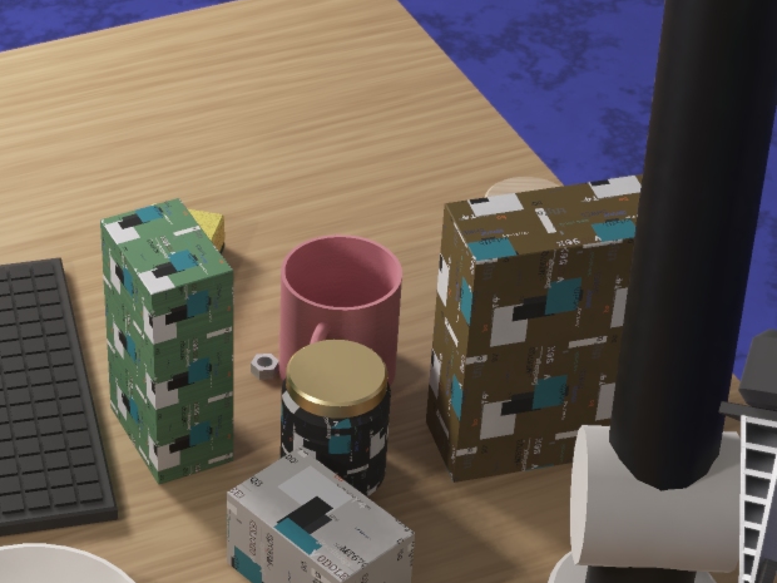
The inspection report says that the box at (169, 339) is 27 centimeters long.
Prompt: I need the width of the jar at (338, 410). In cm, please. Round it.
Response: 10 centimeters

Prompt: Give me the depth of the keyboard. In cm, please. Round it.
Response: 203 centimeters

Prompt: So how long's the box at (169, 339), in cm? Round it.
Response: 27 centimeters

